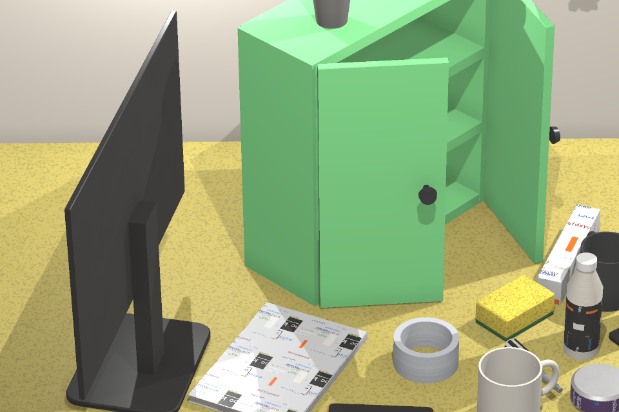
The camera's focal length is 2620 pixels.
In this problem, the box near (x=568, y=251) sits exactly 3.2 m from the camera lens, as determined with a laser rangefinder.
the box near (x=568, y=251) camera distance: 3.2 m.
